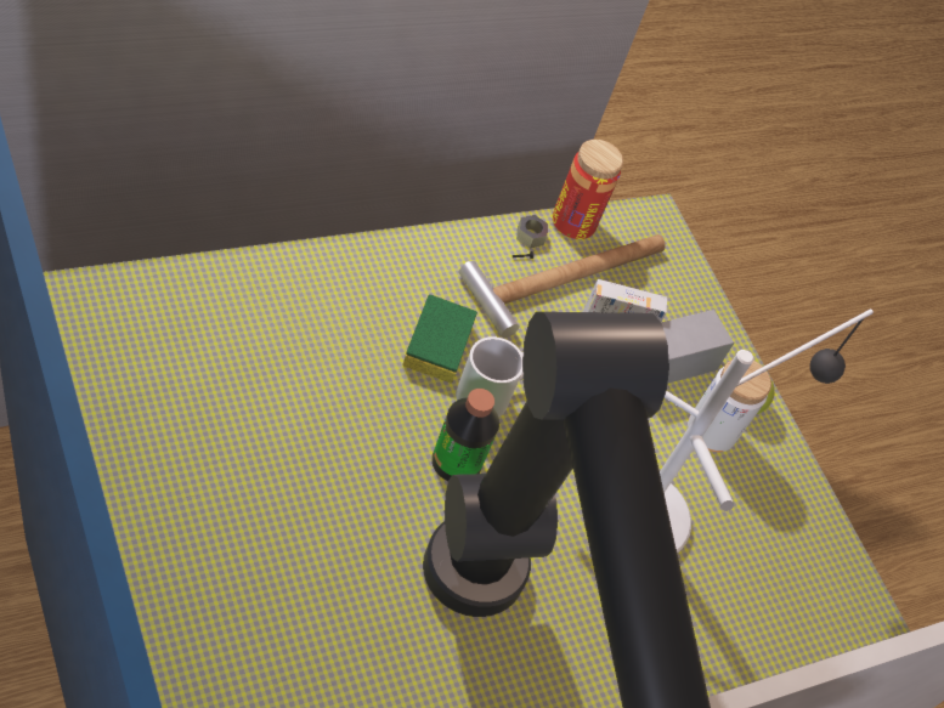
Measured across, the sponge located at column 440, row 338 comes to 7 cm.
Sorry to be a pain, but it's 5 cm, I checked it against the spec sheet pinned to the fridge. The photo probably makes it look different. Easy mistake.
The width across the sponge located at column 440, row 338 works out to 5 cm.
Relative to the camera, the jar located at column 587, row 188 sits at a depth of 128 cm.
